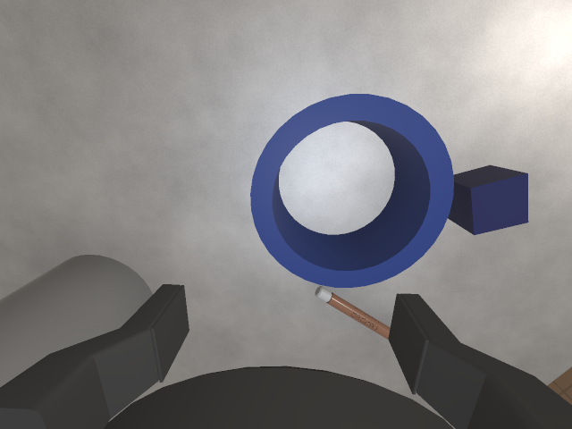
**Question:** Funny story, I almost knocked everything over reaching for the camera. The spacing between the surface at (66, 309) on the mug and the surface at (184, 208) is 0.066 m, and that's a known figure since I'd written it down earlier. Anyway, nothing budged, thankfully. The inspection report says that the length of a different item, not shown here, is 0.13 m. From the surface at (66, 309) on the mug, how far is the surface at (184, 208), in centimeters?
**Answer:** 6.6 centimeters.

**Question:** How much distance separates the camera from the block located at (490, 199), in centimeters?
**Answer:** 10.8 centimeters.

